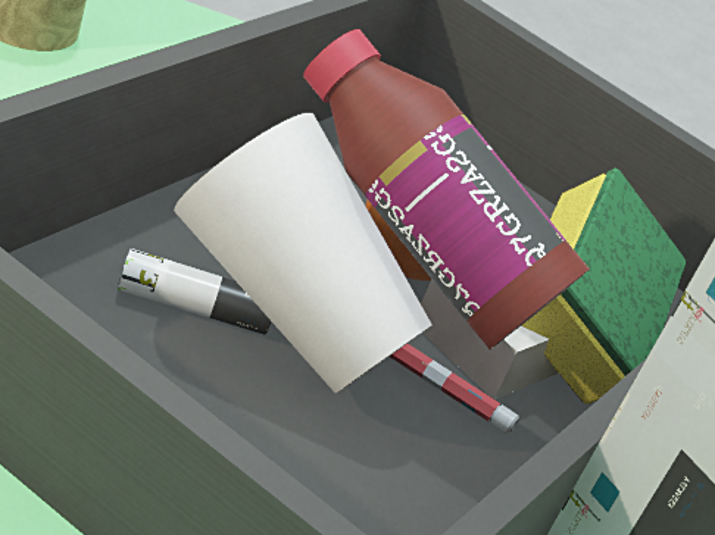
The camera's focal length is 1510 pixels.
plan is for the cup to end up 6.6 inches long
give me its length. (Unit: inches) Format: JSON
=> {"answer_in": 3.9}
